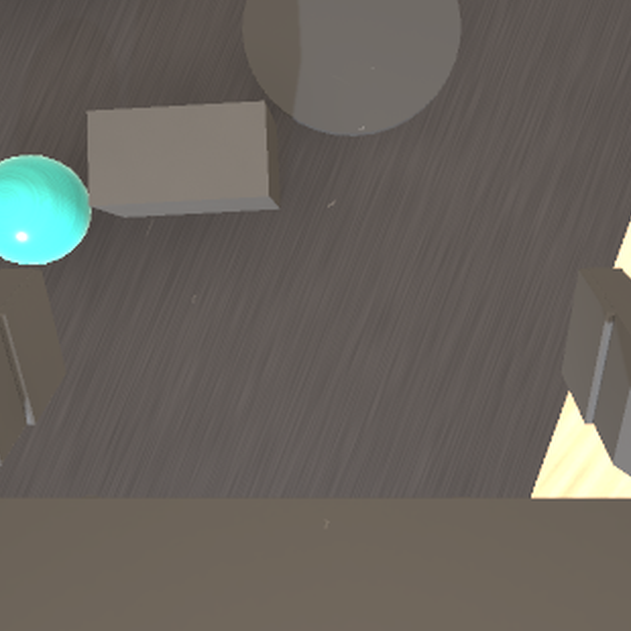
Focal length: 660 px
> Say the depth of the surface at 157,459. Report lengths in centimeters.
roughly 26.6 cm
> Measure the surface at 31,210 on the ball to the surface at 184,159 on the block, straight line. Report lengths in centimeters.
roughly 5.4 cm
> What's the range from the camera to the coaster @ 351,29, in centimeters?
roughly 25.1 cm
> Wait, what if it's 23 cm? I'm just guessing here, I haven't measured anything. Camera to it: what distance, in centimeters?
roughly 25.1 cm
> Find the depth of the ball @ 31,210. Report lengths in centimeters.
roughly 22.7 cm
